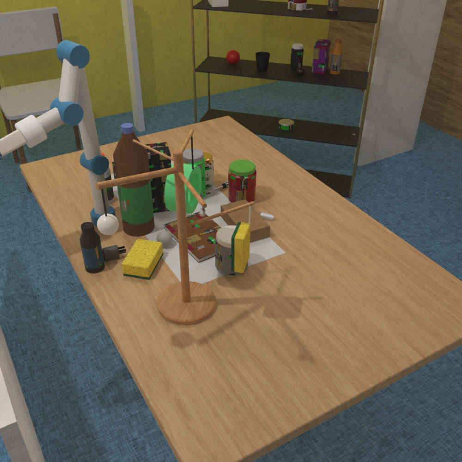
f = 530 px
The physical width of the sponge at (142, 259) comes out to 77 mm.
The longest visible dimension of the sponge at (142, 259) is 110 mm.
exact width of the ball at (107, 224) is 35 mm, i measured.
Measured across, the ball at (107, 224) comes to 35 mm.
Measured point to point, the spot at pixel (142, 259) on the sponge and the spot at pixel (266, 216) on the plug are 365 mm apart.
